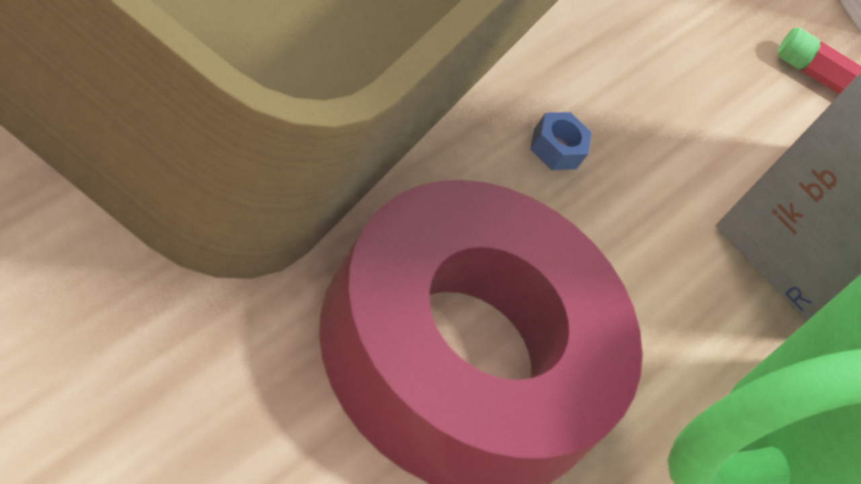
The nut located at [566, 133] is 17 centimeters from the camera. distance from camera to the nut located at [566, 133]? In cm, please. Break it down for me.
Depth = 17.0 cm, as given
There's nothing to calculate: the depth is 17.0 cm.
